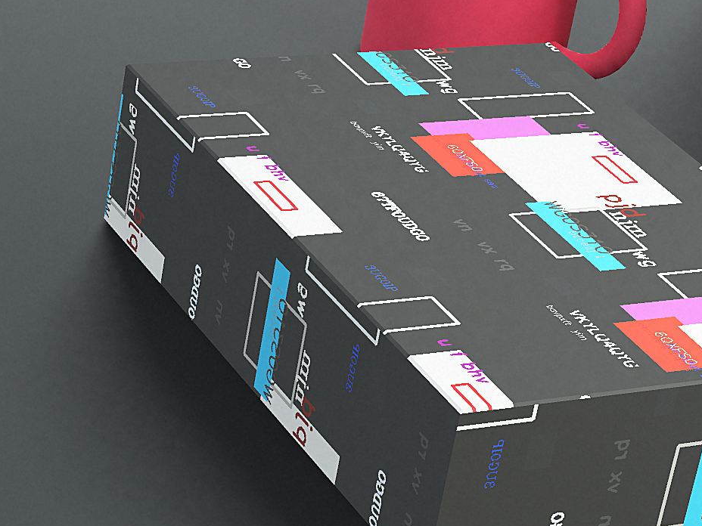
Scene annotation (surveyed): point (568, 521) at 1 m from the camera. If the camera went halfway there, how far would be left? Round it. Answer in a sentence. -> That comes to 0.5 m.
